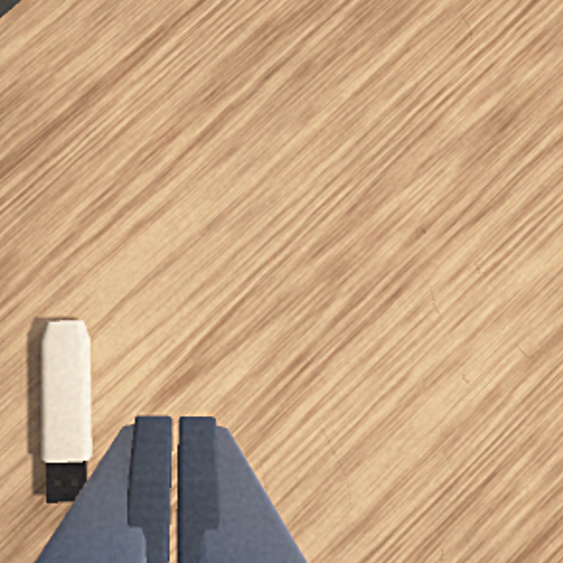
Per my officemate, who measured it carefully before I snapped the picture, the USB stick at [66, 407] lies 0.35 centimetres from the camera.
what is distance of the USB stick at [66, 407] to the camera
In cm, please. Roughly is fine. About 18 centimetres, going by the photo. Is 0.35 centimetres a typo?
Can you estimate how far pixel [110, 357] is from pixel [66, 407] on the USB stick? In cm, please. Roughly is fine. Somewhere around 2 centimetres.
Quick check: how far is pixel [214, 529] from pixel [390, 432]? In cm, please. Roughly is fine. Close to 13 centimetres.
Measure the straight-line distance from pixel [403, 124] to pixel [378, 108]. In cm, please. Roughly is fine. That's roughly 1 centimetre.
